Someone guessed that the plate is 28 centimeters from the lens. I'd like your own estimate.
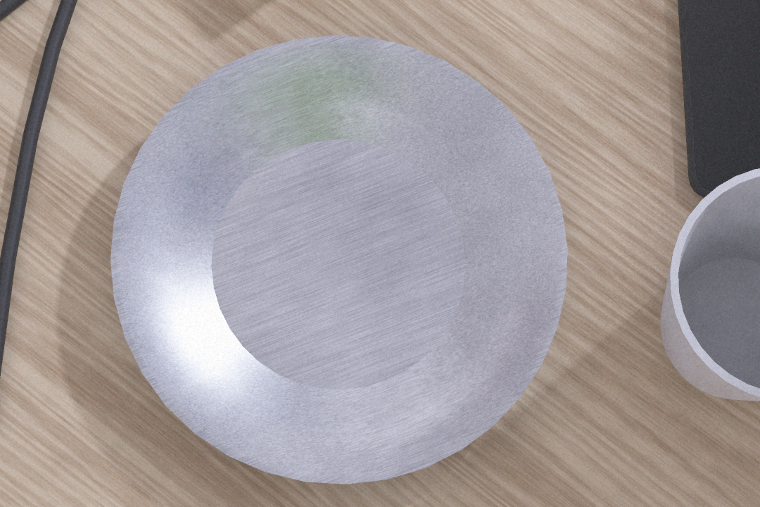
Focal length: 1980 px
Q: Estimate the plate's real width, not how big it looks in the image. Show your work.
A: Depth ≈ 80.9 cm
Opposite edges: (136, 361), (541, 158)
Size in pixels = sqrt((541 - 136)^2 + (361 - 158)^2) = 453 px
True size = depth * size in pixels / focal length = 80.9 * 453 / 1980 = 18.5 cm
